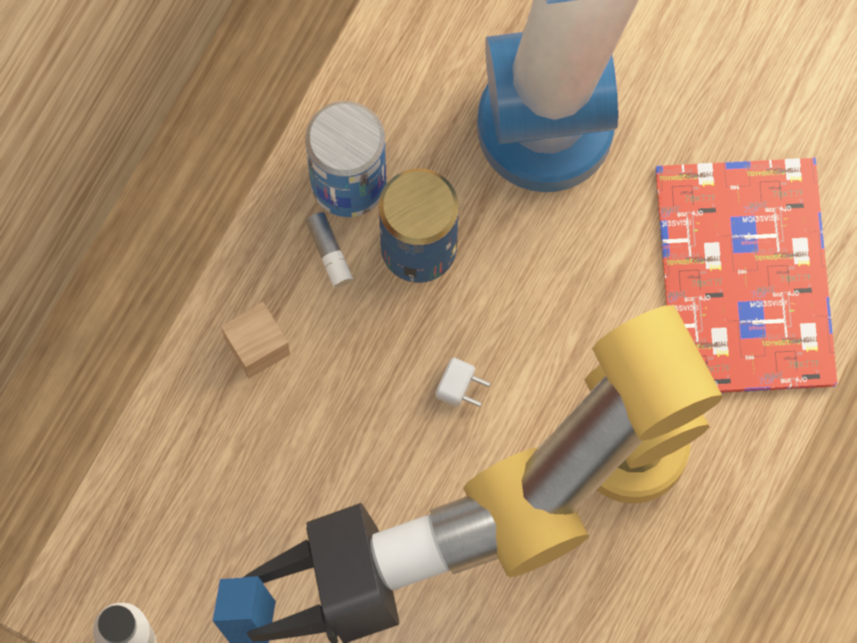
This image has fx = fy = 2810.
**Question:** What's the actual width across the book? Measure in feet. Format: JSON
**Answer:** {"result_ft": 0.5}

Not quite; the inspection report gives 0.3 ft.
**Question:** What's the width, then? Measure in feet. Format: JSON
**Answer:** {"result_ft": 0.3}

